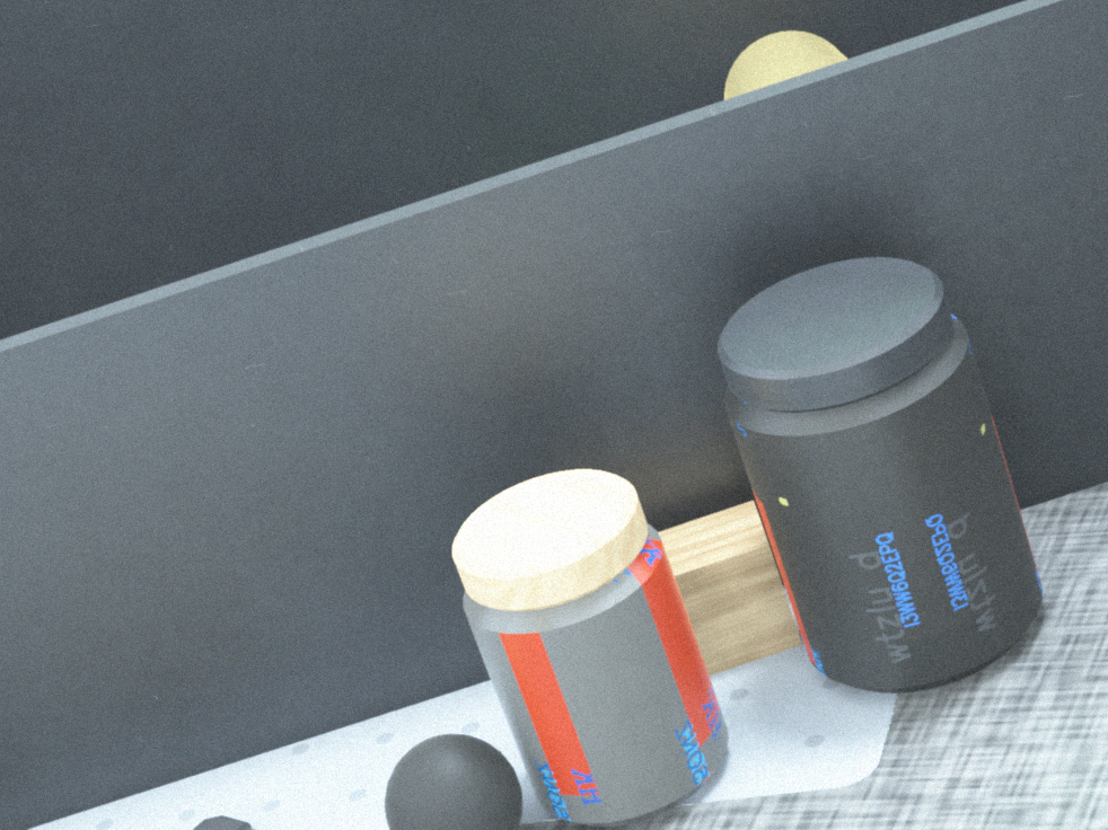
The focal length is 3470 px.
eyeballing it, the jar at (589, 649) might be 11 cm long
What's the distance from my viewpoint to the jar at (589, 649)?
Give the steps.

Real size ≈ 11.0 cm
Opposite edges: (527, 481), (655, 816)
Size in the image = √((655 - 527)² + (816 - 481)²) = 359 px
Depth = focal length · real size / size in the image = 3470 · 11.0 / 359 = 106.3 cm
